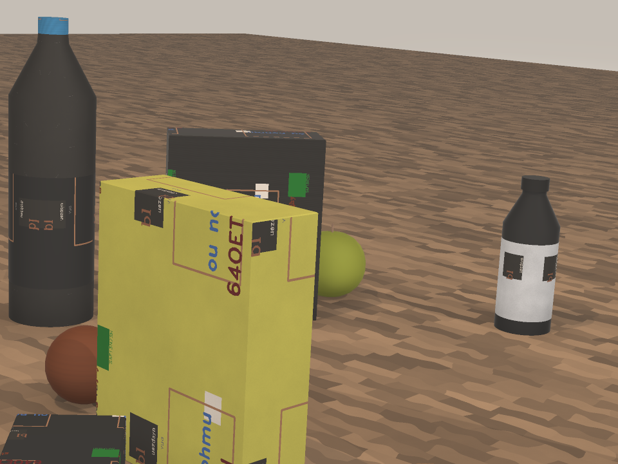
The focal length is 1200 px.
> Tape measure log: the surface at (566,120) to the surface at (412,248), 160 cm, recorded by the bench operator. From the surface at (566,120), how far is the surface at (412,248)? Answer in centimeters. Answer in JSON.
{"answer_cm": 160}
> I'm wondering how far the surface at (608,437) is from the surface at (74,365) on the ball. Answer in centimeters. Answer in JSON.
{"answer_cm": 39.5}
